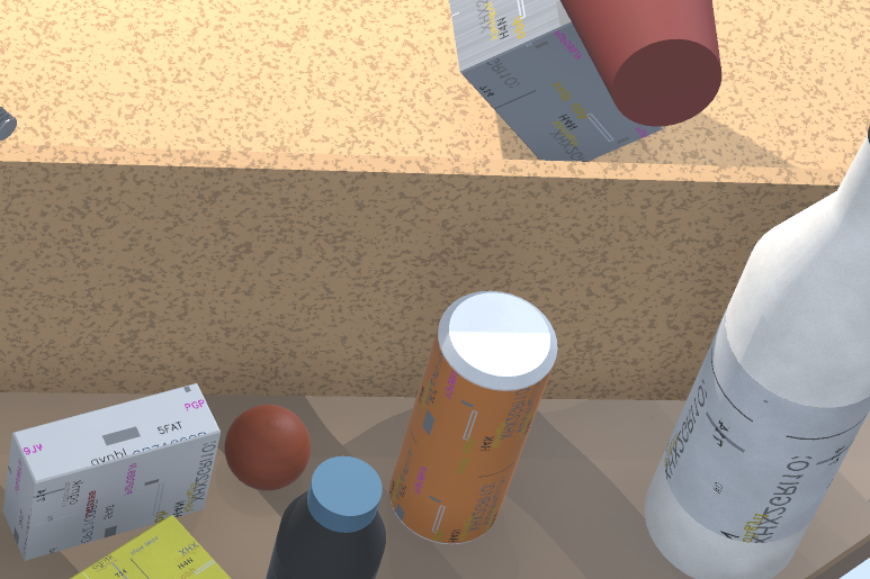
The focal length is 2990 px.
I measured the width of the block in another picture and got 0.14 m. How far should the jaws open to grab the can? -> 0.05 m
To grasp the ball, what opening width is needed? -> 0.04 m
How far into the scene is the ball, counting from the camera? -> 1.36 m
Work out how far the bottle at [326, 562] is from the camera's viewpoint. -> 1.27 m
